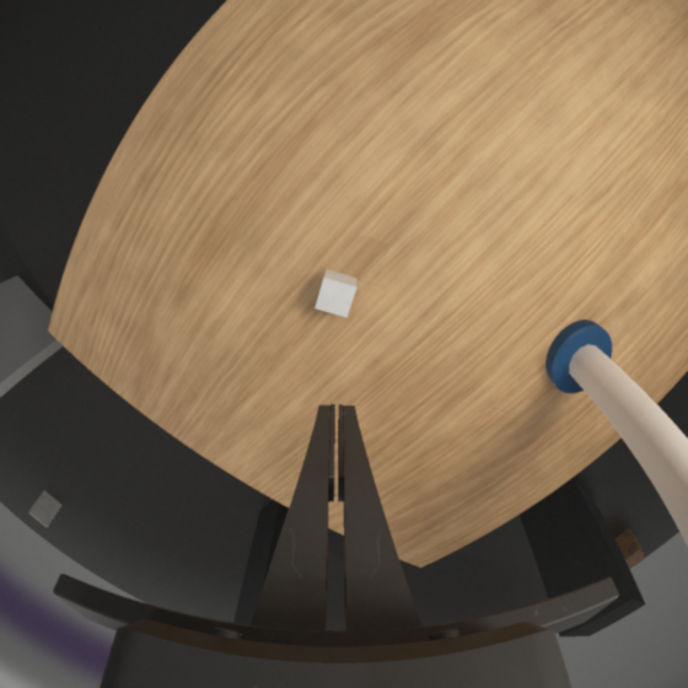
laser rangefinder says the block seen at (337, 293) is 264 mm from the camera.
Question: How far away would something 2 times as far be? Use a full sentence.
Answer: That would be 528 mm.

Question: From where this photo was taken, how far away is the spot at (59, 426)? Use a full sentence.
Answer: Measured from the camera, the spot at (59, 426) is 1297 mm away.

